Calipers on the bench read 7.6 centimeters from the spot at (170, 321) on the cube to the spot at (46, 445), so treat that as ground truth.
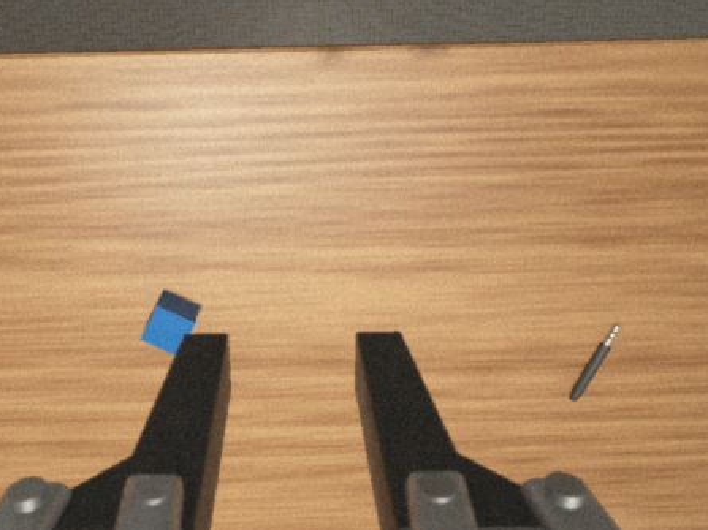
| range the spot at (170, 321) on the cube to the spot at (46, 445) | 7.6 centimeters. |
